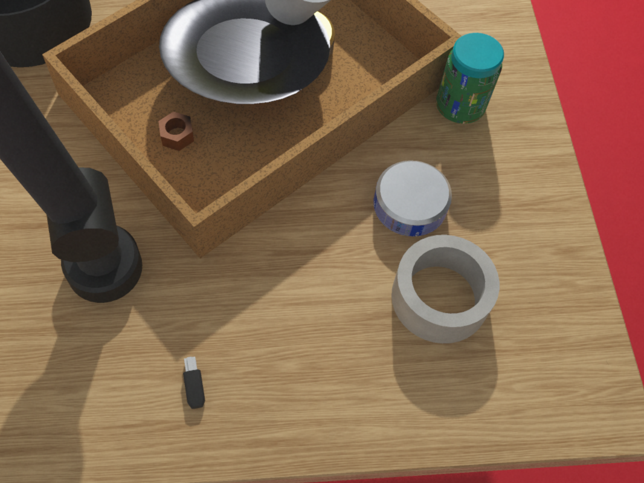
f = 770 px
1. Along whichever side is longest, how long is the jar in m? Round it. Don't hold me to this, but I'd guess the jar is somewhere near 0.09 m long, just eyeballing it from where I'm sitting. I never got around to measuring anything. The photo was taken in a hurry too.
0.11 m
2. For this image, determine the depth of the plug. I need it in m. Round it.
0.79 m
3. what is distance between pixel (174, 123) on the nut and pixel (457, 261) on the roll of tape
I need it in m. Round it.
0.37 m
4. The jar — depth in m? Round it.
0.88 m
